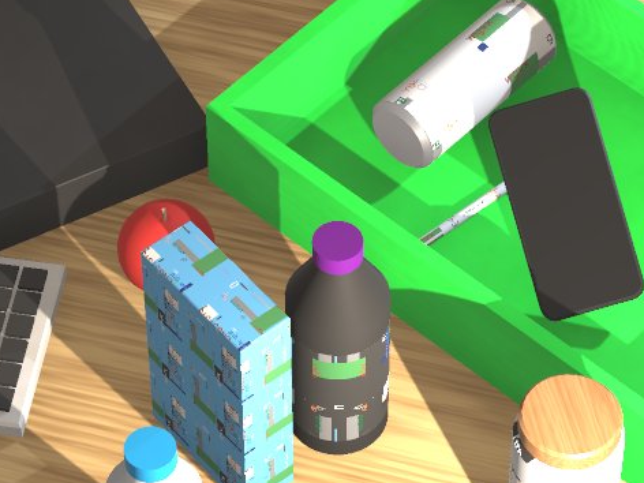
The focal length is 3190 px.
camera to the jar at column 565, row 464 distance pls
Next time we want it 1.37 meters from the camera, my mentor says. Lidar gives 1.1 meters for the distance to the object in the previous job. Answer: ~1.82 meters
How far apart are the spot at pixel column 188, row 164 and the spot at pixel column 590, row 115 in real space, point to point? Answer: ~0.27 meters
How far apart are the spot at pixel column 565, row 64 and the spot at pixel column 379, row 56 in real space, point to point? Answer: ~0.13 meters
